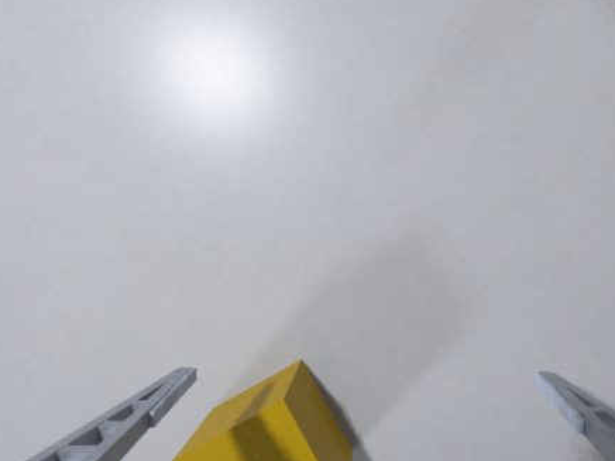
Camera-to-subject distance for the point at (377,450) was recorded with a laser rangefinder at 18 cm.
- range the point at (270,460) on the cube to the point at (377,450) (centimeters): 4.9
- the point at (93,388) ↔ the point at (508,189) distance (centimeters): 16.1
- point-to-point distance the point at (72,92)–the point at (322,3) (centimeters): 9.4
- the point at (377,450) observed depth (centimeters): 18
